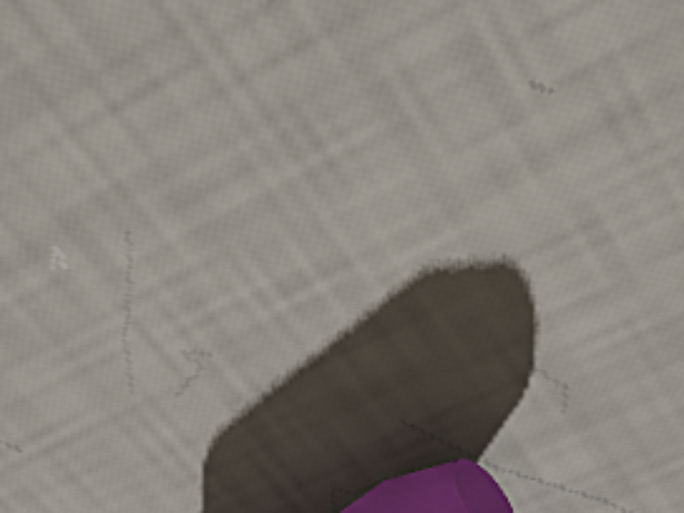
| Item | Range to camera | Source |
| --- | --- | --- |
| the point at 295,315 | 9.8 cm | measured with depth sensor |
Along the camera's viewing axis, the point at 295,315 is 9.8 cm out.
